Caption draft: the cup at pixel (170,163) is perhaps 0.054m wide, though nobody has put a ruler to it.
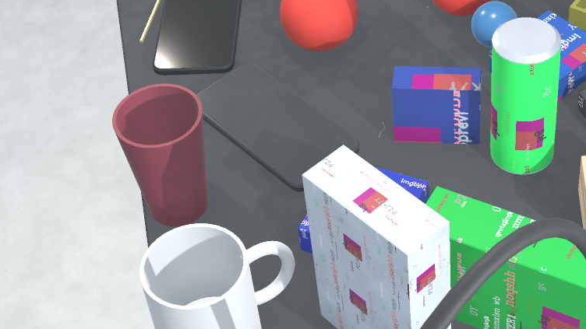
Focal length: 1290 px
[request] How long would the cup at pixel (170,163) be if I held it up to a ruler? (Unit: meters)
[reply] Around 0.118m long.
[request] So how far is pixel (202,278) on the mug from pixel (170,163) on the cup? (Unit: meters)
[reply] Just about 0.092m.
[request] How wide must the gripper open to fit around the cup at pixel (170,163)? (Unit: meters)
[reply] Around 0.063m across.
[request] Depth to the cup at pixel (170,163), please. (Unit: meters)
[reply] Its depth is about 0.998m.
